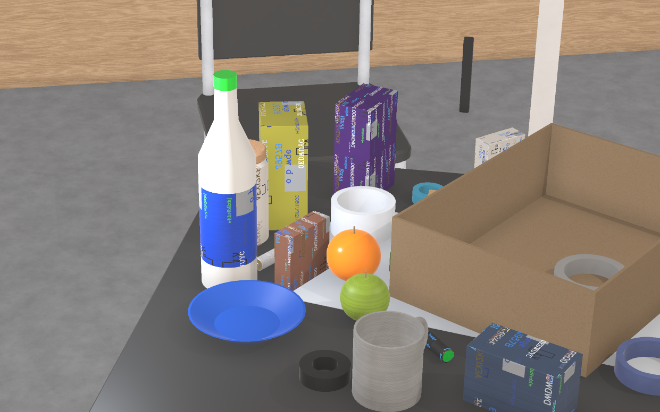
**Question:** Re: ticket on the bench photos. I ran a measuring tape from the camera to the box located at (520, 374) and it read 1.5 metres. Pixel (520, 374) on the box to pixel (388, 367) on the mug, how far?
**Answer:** 0.14 metres

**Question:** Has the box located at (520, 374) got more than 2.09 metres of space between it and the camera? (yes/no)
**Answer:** no

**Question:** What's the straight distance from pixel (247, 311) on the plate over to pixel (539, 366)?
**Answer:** 0.4 metres

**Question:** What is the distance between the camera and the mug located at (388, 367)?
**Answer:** 1.51 metres

